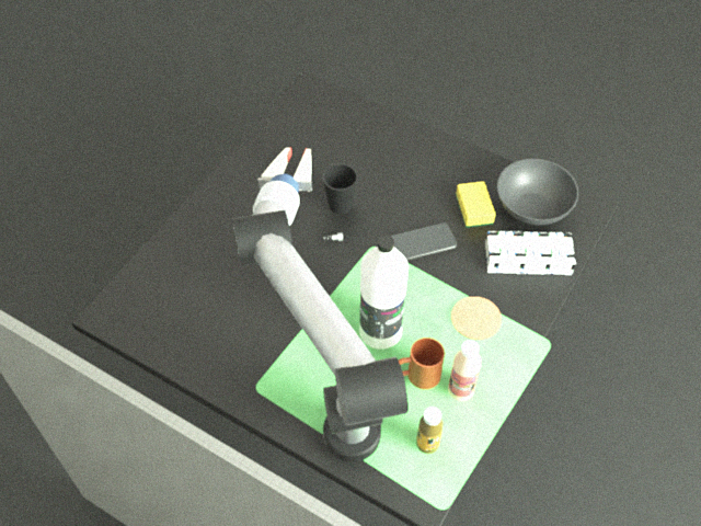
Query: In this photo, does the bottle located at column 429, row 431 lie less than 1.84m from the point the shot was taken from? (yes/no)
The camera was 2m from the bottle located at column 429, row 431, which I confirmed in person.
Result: no
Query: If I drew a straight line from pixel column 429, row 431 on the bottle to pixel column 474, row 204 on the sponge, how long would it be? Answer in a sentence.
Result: I get 0.74m.
